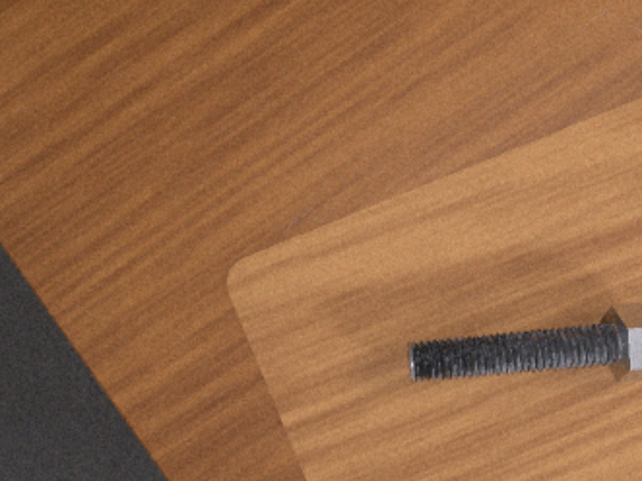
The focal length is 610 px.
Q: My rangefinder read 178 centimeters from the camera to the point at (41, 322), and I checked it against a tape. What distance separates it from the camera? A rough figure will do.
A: 178 centimeters.
